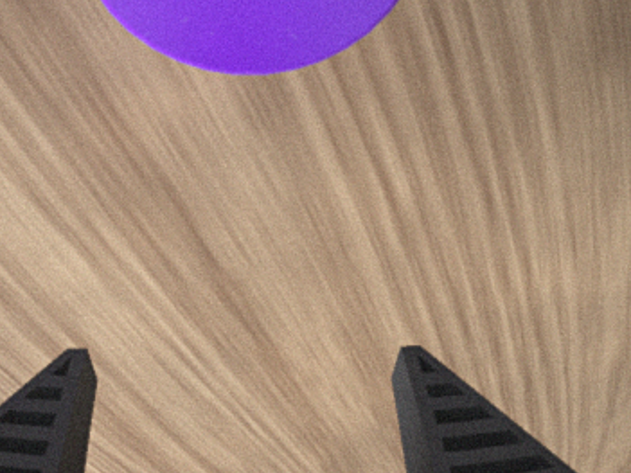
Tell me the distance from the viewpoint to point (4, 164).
Depth: 5.1 in.
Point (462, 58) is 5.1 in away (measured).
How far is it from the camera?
It's 5.1 in away.
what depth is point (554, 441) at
The camera is 10.2 in from point (554, 441).
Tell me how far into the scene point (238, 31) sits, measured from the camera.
3 in.
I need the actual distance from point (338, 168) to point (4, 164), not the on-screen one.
It comes to 3.3 in.
